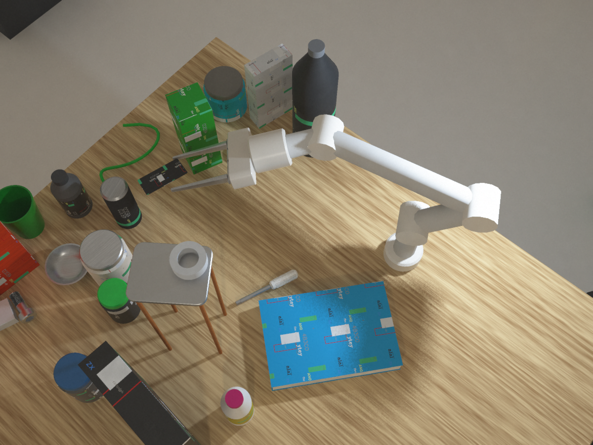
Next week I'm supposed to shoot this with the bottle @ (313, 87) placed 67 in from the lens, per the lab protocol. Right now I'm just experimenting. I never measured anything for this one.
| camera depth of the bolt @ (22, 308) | 50 in |
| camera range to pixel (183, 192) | 55 in |
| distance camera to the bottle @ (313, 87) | 48 in |
